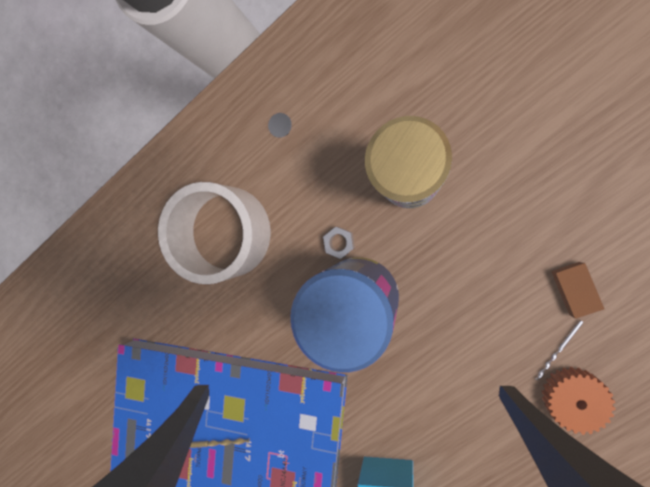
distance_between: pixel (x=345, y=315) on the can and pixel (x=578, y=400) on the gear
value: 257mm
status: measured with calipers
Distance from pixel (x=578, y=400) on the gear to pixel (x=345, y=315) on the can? 257mm.
